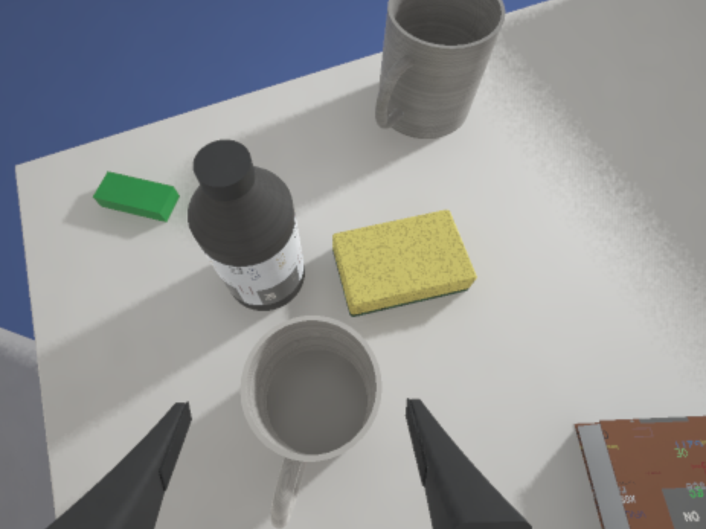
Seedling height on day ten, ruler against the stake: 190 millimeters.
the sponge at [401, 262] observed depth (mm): 325
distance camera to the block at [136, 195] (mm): 353
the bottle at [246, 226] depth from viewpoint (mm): 231
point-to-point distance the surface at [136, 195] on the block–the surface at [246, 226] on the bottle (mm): 181
